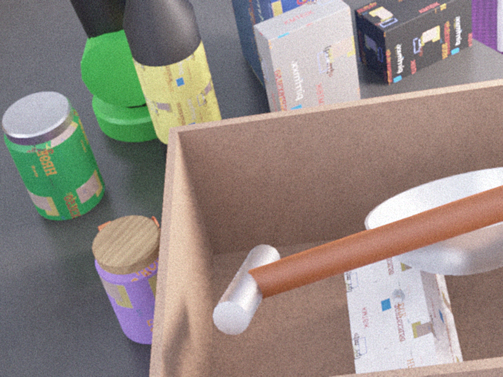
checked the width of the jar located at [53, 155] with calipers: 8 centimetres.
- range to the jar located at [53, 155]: 96.7 centimetres
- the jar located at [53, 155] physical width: 8 centimetres
